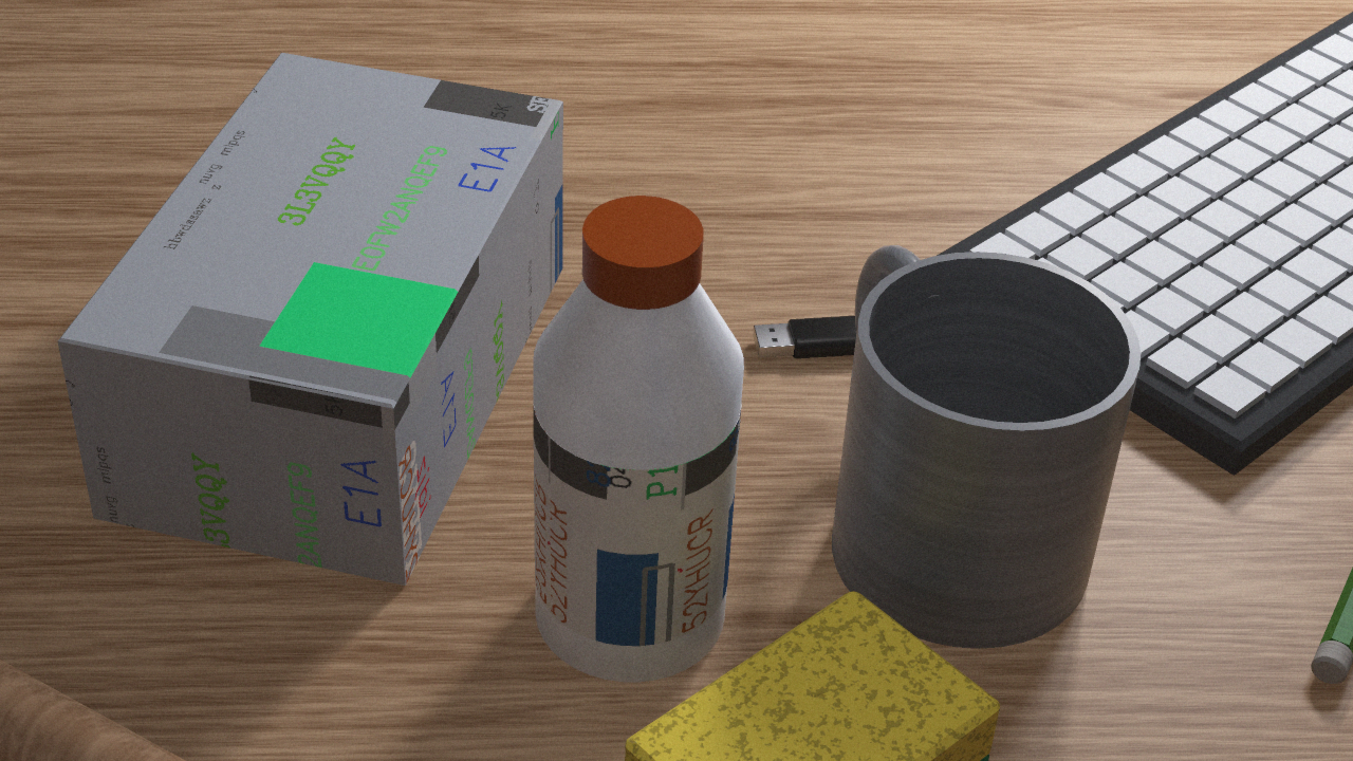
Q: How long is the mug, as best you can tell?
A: 11 cm.
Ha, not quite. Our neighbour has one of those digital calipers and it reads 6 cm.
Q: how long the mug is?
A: 6 cm.
